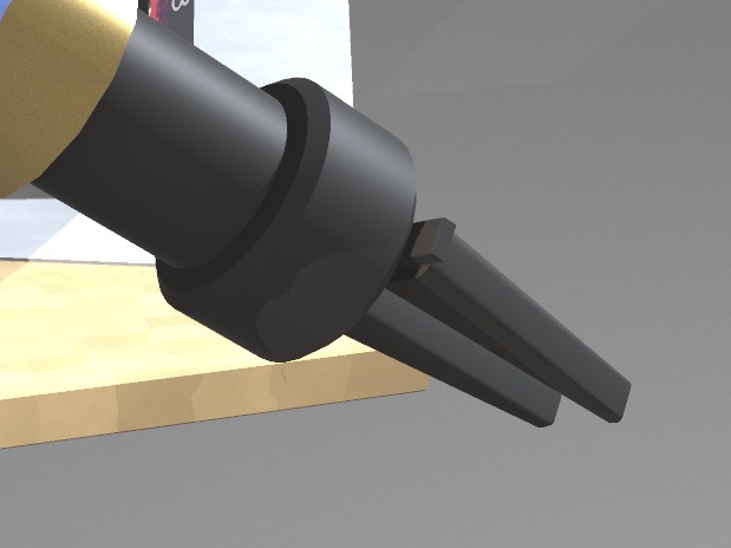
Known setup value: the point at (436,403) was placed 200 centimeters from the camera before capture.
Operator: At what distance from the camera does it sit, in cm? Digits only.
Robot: 200
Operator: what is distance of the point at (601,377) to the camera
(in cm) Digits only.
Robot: 70.5
